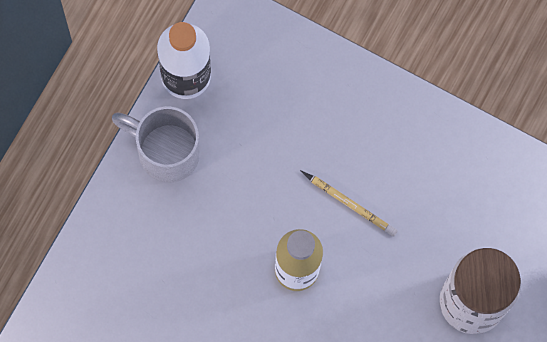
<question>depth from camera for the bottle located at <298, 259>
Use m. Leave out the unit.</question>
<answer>2.11</answer>
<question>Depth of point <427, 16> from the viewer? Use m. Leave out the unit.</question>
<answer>3.1</answer>
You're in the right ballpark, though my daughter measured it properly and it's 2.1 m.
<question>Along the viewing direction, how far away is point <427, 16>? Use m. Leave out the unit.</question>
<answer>2.1</answer>
